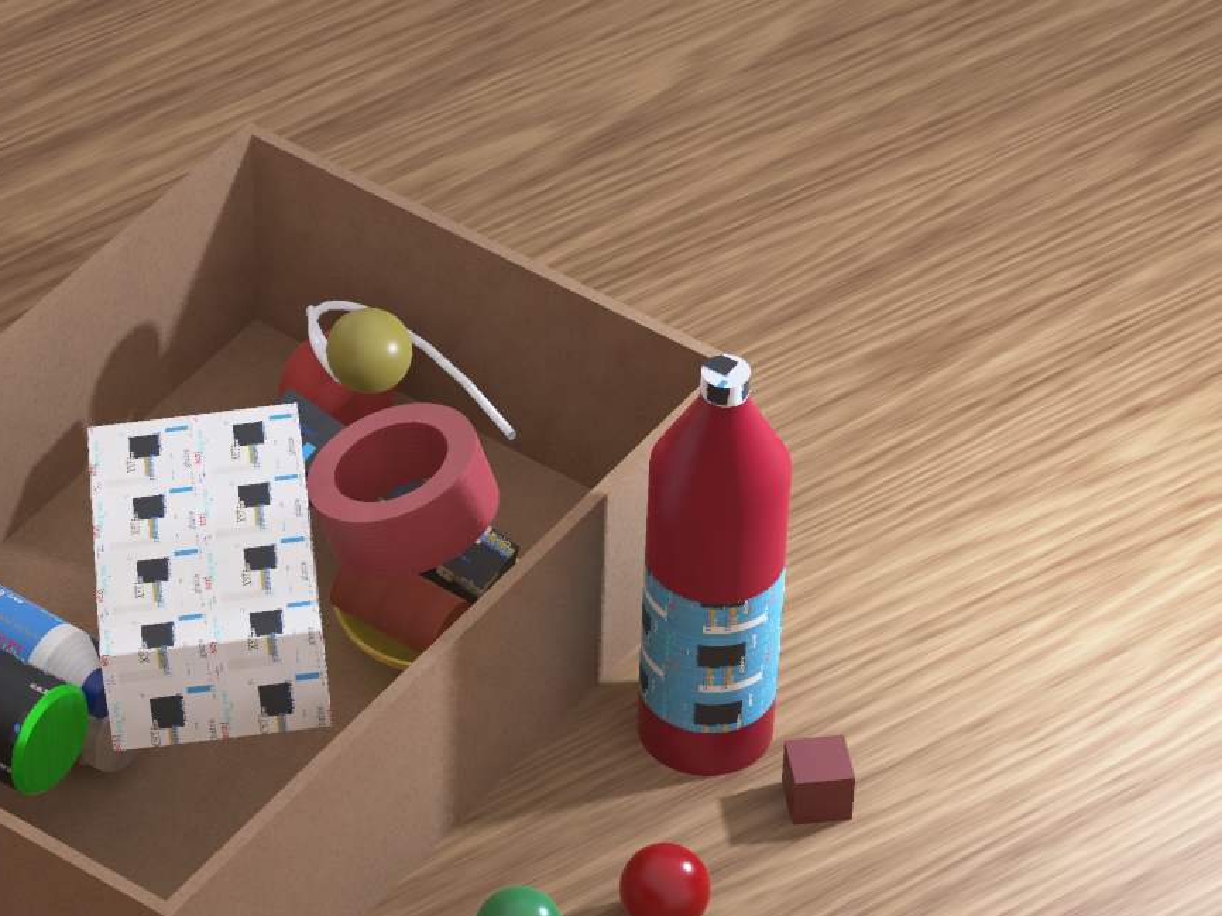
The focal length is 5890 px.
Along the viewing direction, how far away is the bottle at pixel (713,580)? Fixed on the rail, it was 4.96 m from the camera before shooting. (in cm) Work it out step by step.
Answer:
Distance from the camera ≈ 496.0 cm, as given
So the depth is 496.0 cm.
